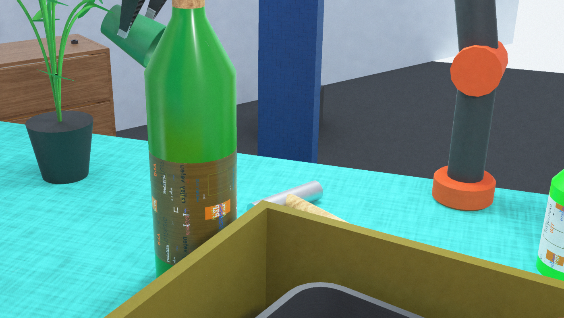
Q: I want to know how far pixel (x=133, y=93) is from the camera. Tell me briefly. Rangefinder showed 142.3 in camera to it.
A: 142.3 in.
